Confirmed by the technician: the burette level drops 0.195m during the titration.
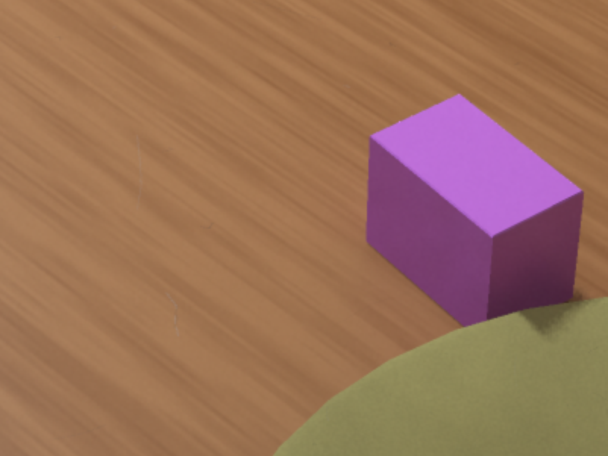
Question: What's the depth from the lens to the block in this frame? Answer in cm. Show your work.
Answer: Actual size ≈ 6.5 cm
Edge pixels: (370, 138), (573, 297)
Size in the image = √((573 - 370)² + (297 - 138)²) = 258 px
Focal length ≈ 2570 px
Distance = focal length · actual size / size in the image = 2570 · 6.5 / 258 = 64.7 cm
